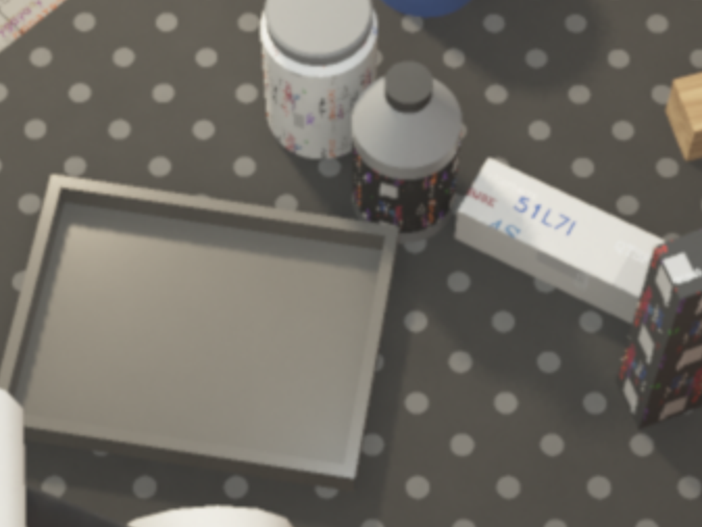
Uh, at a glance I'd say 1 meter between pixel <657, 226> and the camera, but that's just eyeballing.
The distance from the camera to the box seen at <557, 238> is 1.4 meters.
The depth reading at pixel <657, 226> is 1.45 meters.
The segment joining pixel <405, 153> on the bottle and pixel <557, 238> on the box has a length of 0.13 meters.
